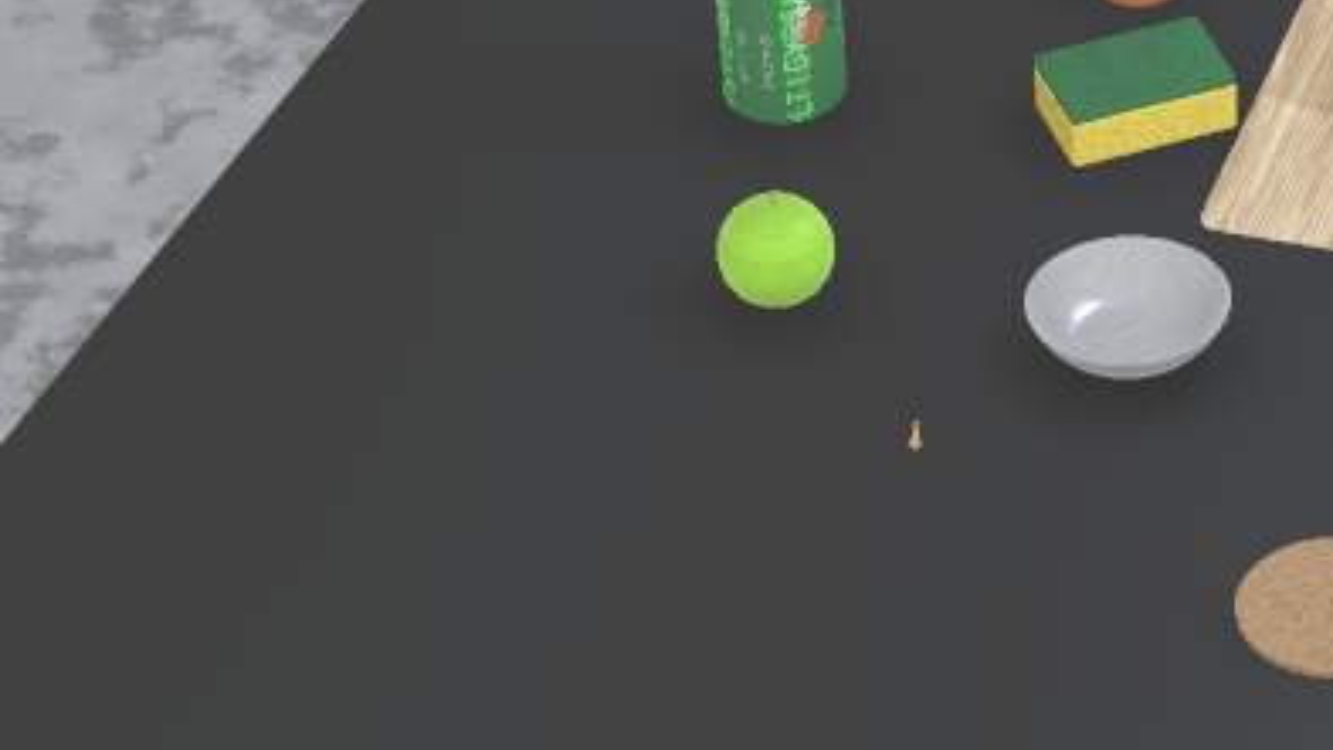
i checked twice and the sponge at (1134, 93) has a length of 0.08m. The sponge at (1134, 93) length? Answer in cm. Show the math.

True size ≈ 8.0 cm (from the question)
No estimate is needed, so the answer is 8.0 cm.
